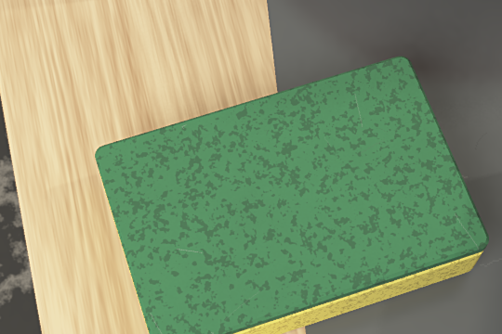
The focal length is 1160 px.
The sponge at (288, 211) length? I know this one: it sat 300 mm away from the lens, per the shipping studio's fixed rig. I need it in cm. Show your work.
Depth = 30.0 cm (your figure)
Edges: (127, 260), (454, 160)
Size in the image = √((454 − 127)² + (260 − 160)²) = 342 px
True size = depth × size in the image / focal length = 30.0 × 342 / 1160 = 8.8 cm
